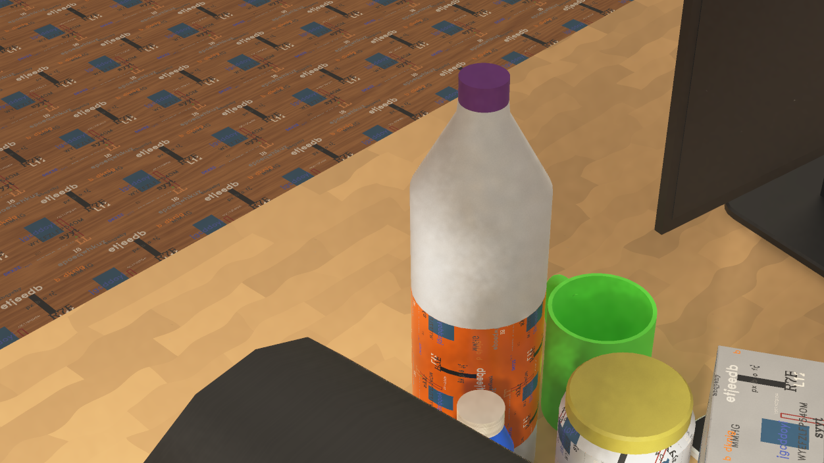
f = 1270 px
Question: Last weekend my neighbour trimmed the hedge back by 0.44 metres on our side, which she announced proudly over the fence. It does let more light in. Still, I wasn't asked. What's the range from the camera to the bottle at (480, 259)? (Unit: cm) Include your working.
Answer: Actual size ~ 8.5 cm
Opposite edges: (411, 256), (547, 265)
Size in the image = sqrt((547 - 411)**2 + (265 - 256)**2) = 136 px
Distance from the camera = focal length * actual size / size in the image = 1270 * 8.5 / 136 = 79.4 cm
